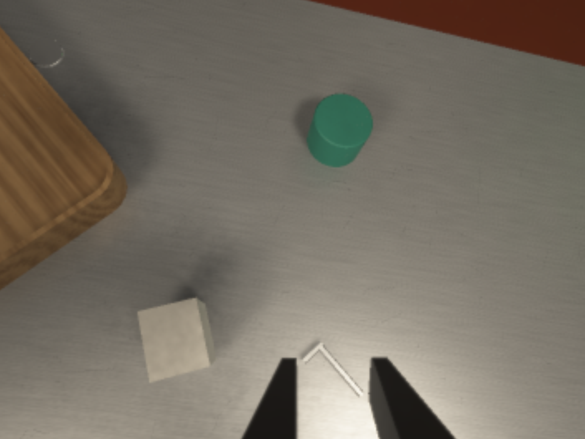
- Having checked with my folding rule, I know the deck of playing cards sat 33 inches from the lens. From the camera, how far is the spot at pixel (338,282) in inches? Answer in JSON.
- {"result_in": 10.2}
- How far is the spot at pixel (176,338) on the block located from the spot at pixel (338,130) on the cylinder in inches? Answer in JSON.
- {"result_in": 6.8}
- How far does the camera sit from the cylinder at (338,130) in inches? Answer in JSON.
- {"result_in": 10.3}
